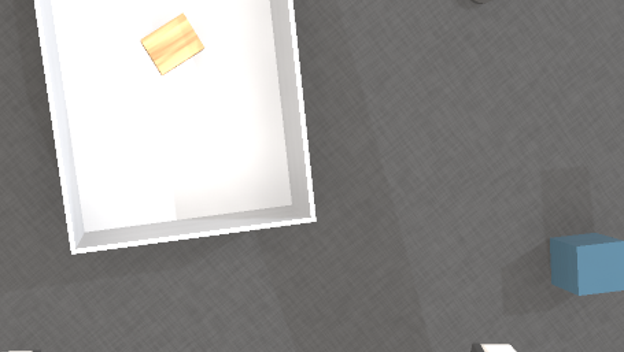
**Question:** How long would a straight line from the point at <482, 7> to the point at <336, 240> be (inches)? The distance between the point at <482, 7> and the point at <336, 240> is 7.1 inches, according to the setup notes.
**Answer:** 7.1

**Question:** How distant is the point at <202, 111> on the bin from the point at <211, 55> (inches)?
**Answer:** 1.4

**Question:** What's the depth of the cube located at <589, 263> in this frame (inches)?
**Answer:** 19.8

